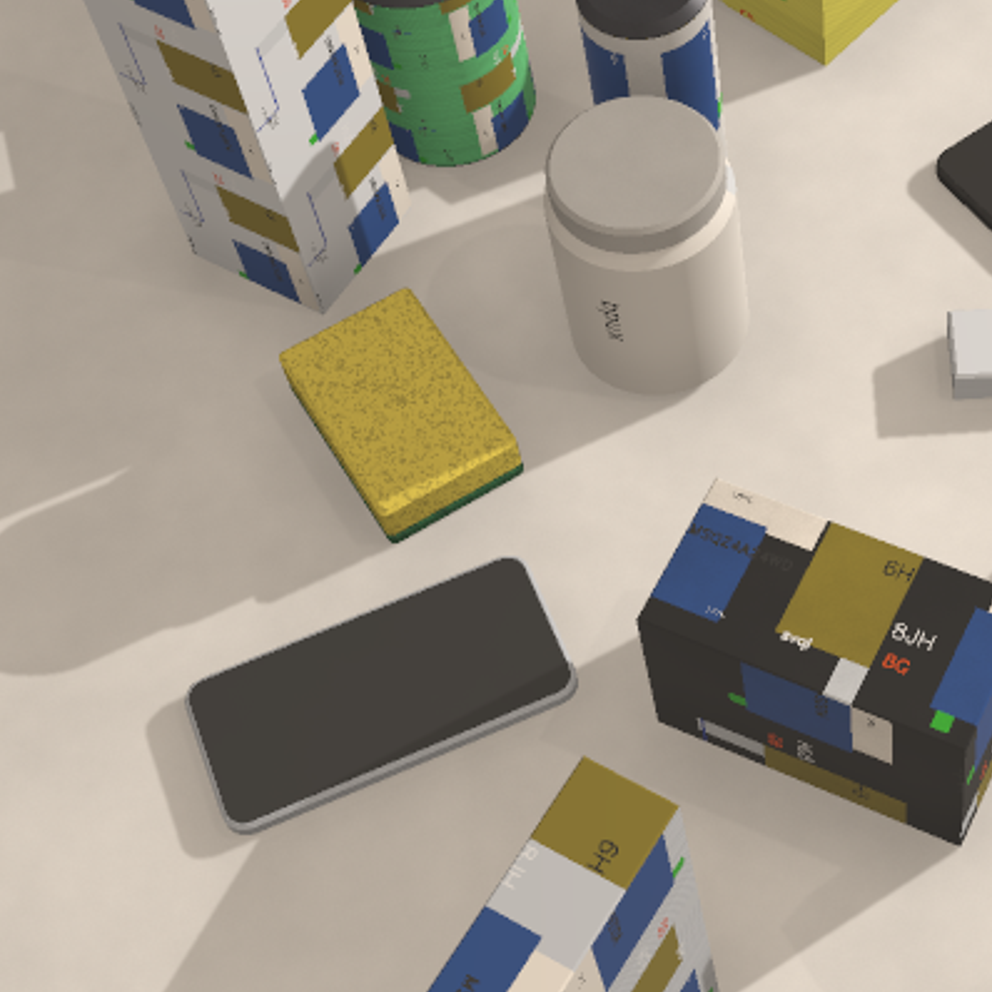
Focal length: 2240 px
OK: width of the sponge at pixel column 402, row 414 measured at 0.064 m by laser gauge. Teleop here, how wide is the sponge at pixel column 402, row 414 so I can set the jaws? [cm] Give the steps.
Physical size: about 6.4 cm (from the question)
No estimate is needed, so the answer is 6.4 cm.
